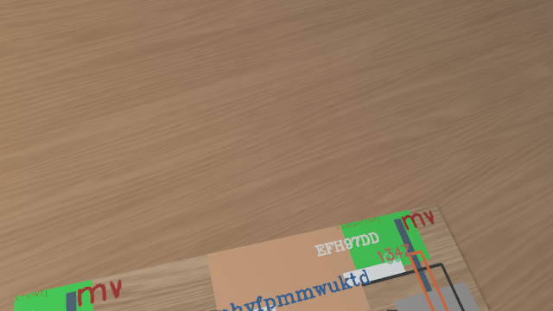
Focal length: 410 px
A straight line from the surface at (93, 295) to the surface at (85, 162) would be 10.9 cm long.
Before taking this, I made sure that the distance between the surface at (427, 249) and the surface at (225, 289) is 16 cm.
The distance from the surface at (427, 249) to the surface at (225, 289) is 16 cm.
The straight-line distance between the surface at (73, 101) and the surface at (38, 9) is 12.7 cm.
